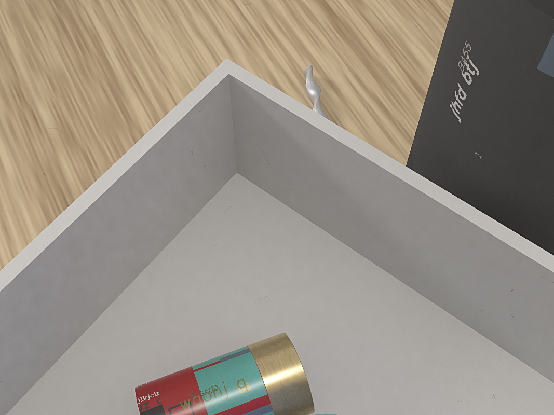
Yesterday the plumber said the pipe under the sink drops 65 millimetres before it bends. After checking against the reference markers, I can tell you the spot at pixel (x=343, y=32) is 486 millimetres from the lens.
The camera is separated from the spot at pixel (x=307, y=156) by 356 millimetres.
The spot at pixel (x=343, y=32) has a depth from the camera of 486 millimetres.
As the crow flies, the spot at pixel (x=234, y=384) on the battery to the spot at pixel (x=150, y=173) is 106 millimetres.
